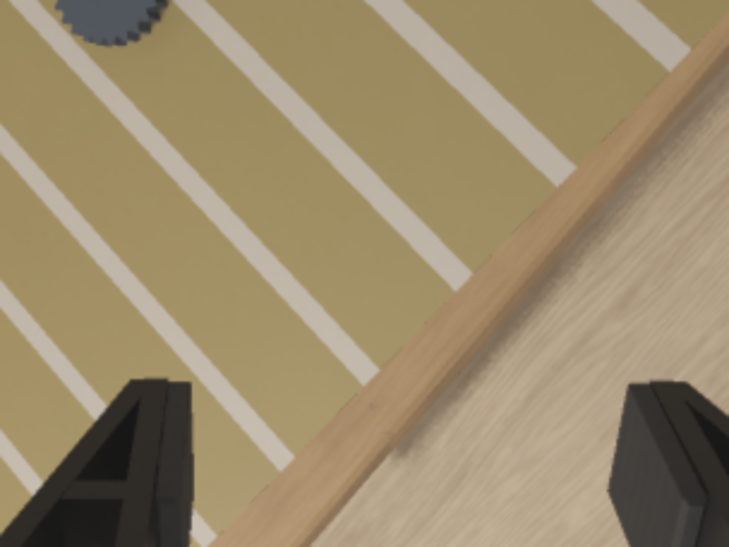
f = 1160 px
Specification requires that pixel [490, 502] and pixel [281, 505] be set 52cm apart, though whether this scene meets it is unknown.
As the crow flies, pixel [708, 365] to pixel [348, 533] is 35.5cm.
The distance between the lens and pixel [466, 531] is 101.7cm.
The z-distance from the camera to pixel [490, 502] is 100.6cm.
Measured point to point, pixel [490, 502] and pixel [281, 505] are 67.6cm apart.
